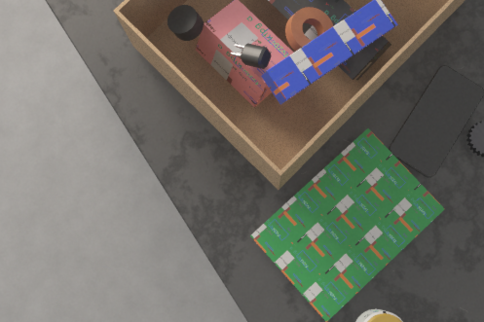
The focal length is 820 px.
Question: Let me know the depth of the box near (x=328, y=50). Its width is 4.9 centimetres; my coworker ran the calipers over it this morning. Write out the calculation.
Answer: True size = 4.9 cm (as stated)
Opposite edges: (319, 35), (339, 64)
Size in the image = sqrt((339 - 319)**2 + (64 - 35)**2) = 35 px
Depth = focal length * true size / size in the image = 820 * 4.9 / 35 = 114.8 cm
